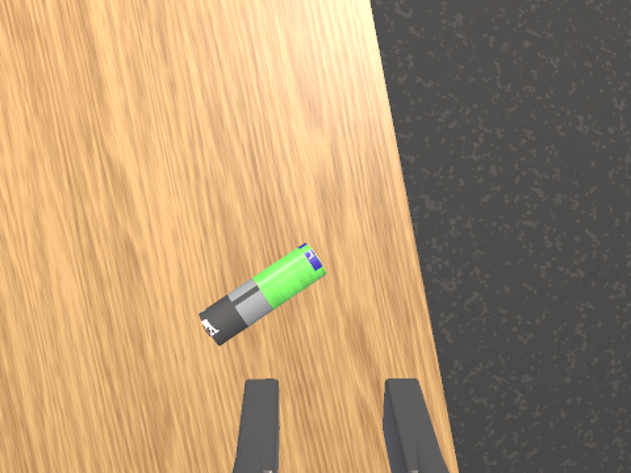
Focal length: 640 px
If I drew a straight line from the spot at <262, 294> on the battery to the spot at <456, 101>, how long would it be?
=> 0.16 m
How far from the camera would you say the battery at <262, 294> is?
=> 0.34 m
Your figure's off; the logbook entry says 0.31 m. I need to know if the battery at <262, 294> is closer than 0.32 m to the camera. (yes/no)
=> yes
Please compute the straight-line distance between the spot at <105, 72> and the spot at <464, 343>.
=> 0.23 m
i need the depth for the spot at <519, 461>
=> 0.36 m
